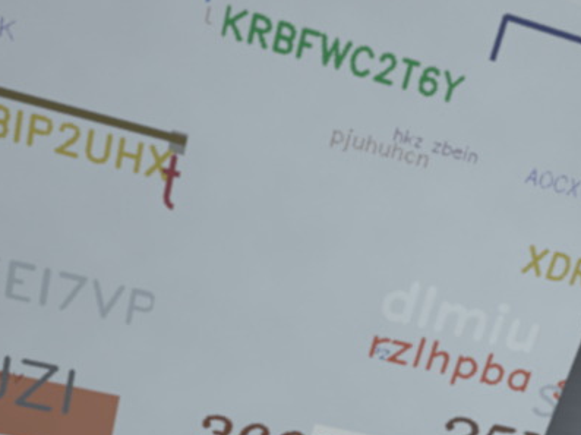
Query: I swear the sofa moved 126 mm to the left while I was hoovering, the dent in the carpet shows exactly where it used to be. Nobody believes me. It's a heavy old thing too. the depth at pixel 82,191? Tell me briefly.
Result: 174 mm.
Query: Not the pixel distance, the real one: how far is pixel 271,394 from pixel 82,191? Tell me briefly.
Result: About 83 mm.
